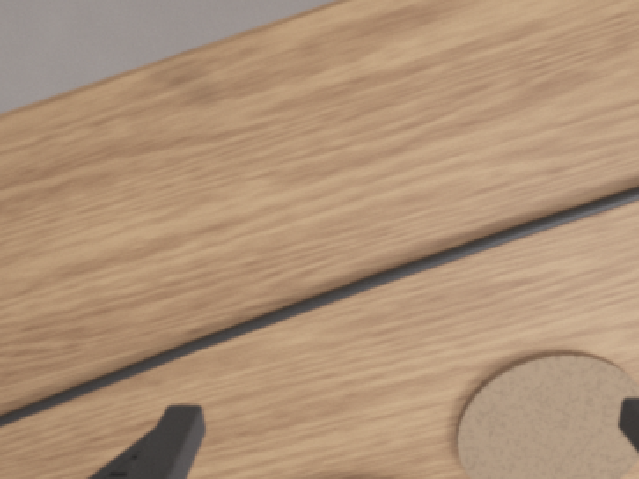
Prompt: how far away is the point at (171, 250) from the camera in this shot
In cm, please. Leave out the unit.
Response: 18.8

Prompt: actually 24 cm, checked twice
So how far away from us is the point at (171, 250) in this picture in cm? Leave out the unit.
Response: 24

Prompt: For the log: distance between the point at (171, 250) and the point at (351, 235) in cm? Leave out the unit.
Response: 9.6

